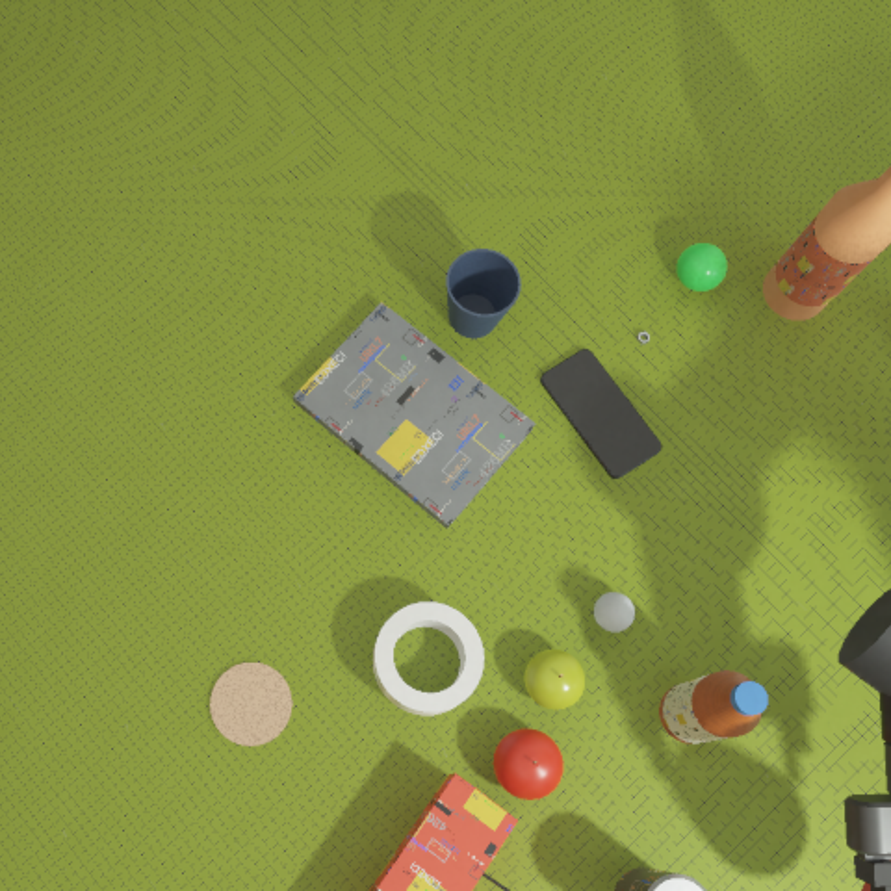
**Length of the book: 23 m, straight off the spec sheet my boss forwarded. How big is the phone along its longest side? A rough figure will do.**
Around 15cm.

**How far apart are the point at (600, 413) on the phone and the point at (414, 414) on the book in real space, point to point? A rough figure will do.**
Around 22cm.

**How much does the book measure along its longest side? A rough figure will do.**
That 23 m doesn't fit this picture. I'd estimate 23cm.

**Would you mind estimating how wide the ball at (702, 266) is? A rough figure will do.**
Around 6cm.

